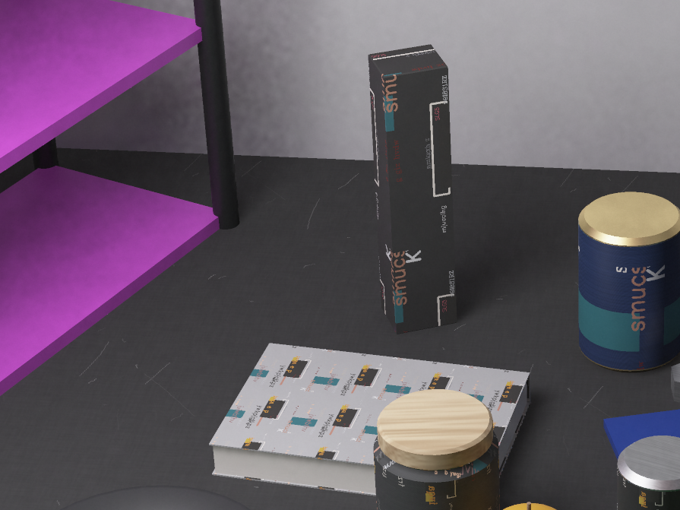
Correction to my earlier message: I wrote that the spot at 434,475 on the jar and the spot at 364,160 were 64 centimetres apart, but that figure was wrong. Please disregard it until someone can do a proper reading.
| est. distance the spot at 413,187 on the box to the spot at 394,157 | 3 centimetres |
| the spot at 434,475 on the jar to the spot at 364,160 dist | 58 centimetres |
